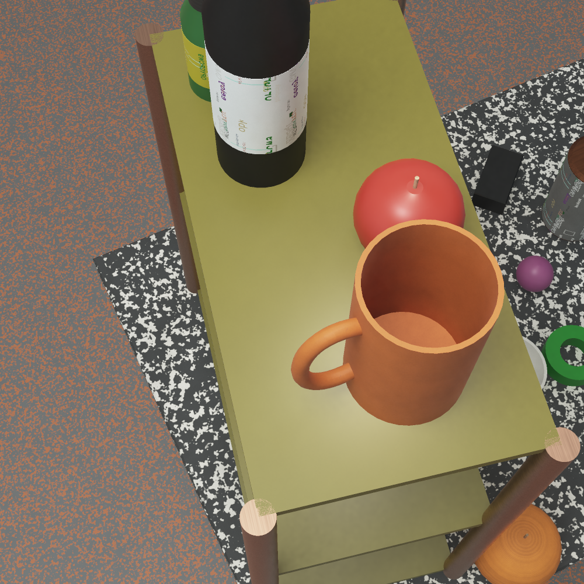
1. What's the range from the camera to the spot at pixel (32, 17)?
Roughly 232.1 centimeters.
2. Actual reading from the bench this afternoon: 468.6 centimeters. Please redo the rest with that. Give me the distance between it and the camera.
The camera is 468.6 centimeters from the spot at pixel (32, 17).
